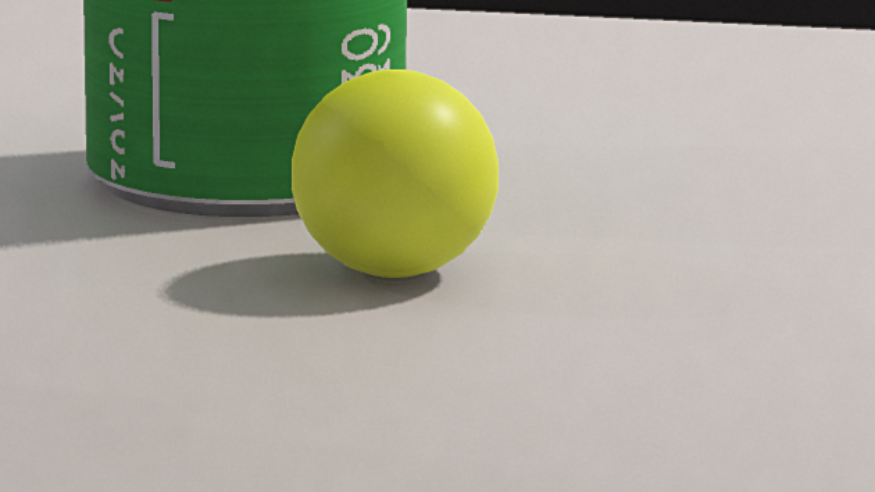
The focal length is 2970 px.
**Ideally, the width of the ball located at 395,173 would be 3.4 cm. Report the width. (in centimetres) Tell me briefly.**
I'd say 4.2 cm.

